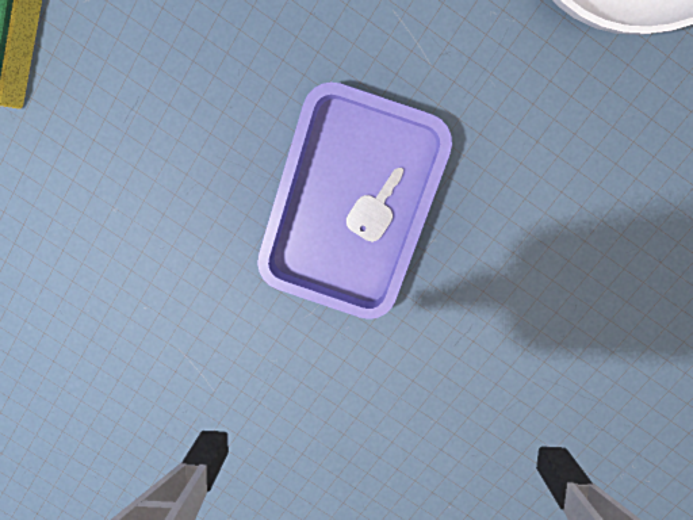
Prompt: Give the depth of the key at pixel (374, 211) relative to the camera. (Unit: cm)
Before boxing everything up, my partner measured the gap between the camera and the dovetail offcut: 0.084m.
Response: about 27.6 cm

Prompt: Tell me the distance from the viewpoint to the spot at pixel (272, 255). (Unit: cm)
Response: about 28.3 cm

